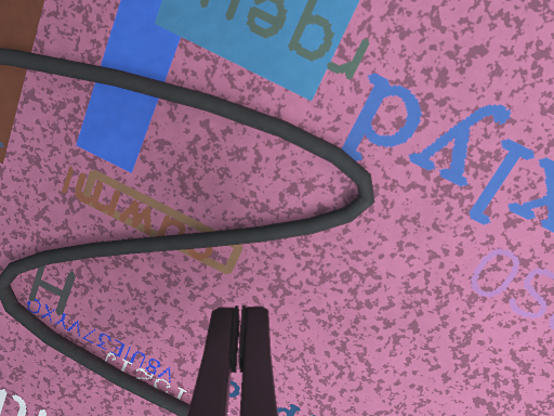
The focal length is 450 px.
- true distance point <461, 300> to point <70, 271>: 0.128m.
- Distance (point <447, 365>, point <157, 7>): 0.139m.
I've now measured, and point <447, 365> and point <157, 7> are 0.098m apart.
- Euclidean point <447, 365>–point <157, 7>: 0.098m.
